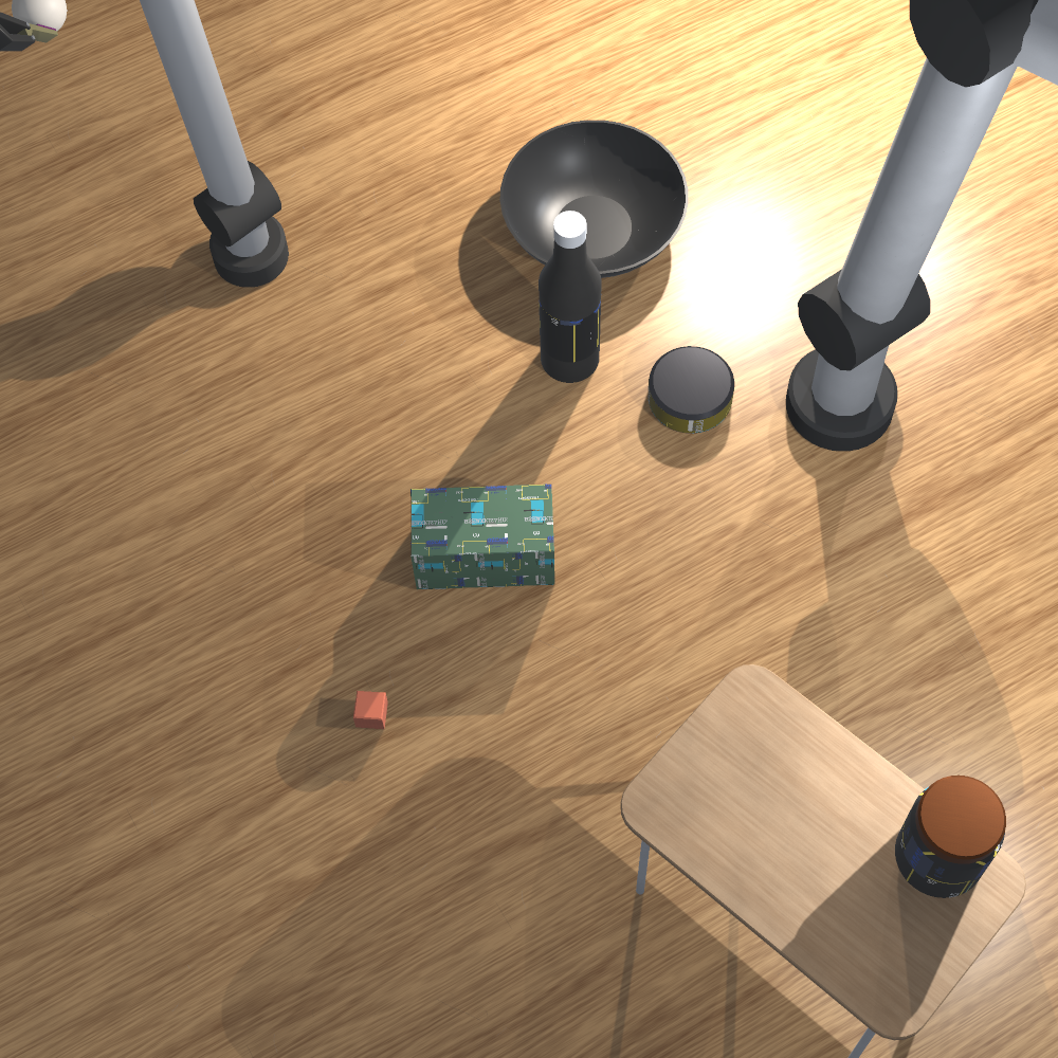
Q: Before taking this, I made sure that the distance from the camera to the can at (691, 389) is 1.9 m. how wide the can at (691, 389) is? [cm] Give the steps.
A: Depth = 190.0 cm (your figure)
Endpoints: (648, 389), (733, 389)
Apparent size = 733 − 648 = 85 px
Focal length ≈ 1910 px
Real size = depth × apparent size / focal length = 190.0 × 85 / 1910 = 8.5 cm
